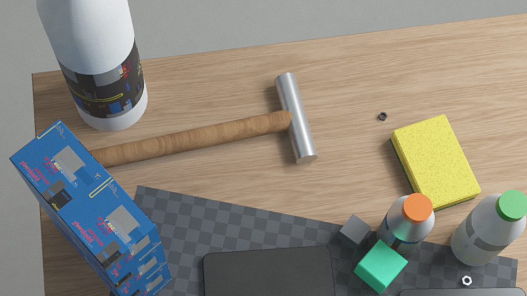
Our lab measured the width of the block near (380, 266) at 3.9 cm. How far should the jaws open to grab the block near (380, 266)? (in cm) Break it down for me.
True size = 3.9 cm (from the question)
There's nothing to calculate: the width is 3.9 cm.
